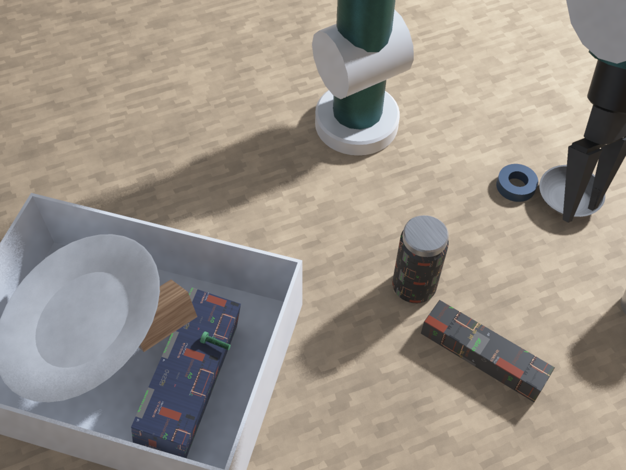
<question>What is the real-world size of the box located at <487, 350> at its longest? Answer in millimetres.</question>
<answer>I'd put the box located at <487, 350> at 179 millimetres.</answer>
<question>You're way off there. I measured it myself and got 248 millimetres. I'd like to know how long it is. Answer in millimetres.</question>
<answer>248 millimetres.</answer>
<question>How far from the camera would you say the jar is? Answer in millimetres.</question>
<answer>It's 1475 millimetres away.</answer>
